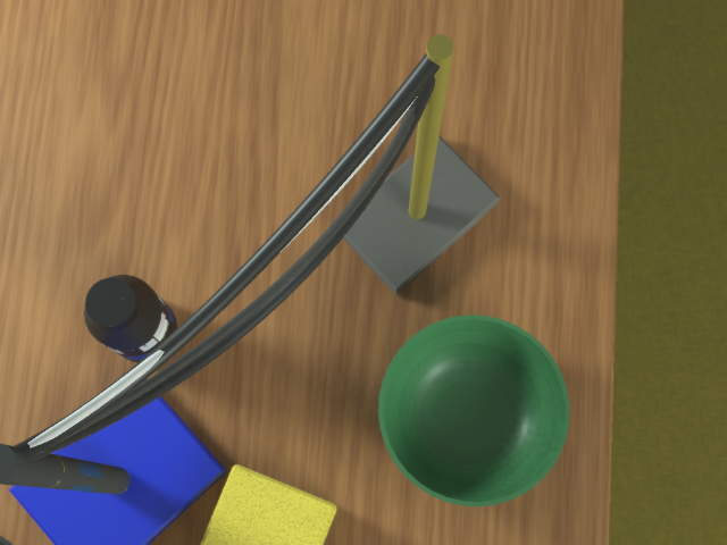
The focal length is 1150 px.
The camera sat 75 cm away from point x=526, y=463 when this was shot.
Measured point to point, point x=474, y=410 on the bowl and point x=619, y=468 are 87 cm apart.
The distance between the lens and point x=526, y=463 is 75 cm.
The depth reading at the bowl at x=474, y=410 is 78 cm.
